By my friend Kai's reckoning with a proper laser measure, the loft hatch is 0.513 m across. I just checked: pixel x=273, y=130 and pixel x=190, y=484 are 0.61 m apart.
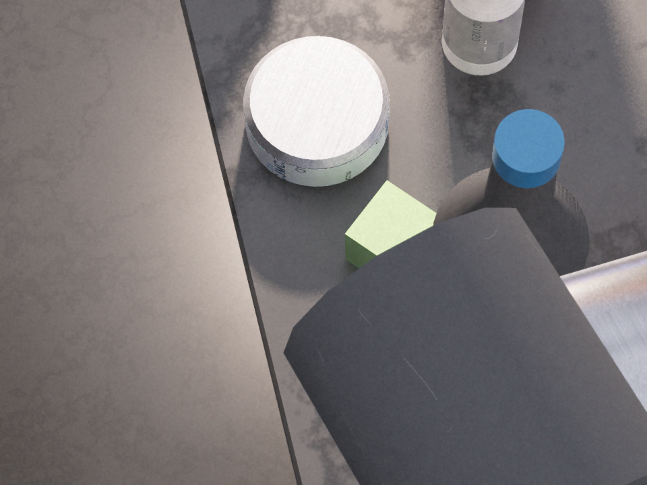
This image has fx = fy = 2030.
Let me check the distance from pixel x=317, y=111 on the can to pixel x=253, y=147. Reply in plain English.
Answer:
It comes to 0.04 m.
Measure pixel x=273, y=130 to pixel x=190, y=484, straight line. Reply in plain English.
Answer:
0.61 m
